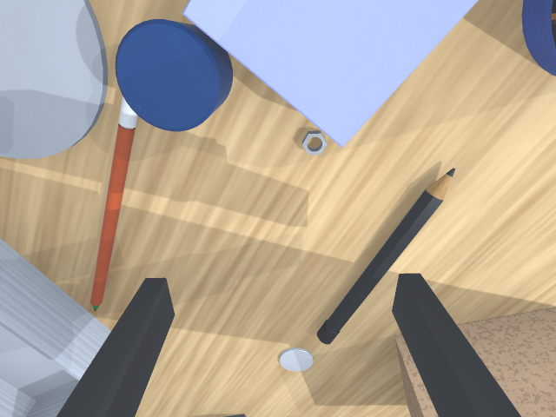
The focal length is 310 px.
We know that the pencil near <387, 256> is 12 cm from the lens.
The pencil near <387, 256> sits 12 cm from the camera.
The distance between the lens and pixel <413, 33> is 6.7 cm.
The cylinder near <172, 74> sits 7.5 cm from the camera.
